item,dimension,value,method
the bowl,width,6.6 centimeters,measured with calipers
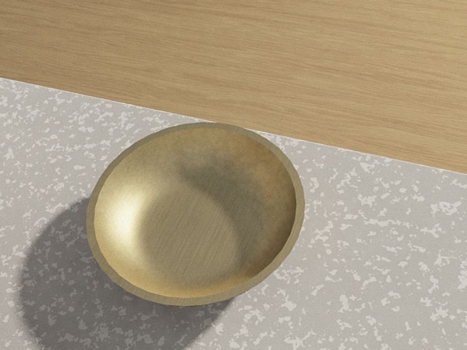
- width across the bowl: 6.6 centimeters
